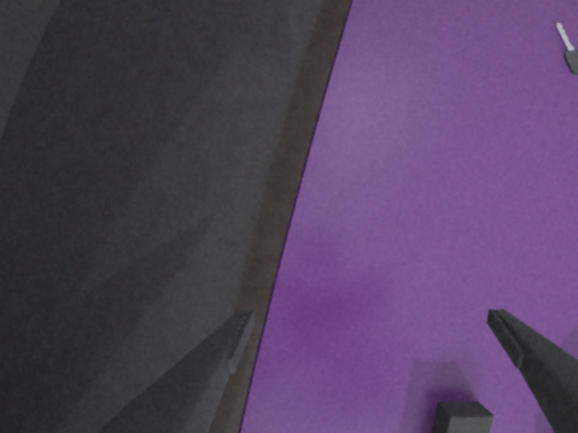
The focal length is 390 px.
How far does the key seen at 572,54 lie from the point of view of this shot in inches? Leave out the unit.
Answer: 9
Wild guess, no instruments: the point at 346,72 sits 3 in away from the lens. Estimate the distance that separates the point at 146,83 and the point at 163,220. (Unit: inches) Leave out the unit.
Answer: 2
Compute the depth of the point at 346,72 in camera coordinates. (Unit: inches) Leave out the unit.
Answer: 10
